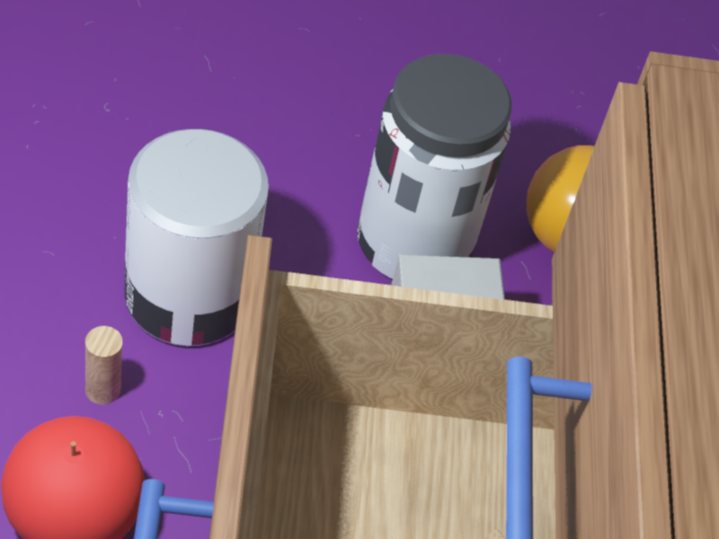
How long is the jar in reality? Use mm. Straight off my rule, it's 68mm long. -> The answer is 68mm.
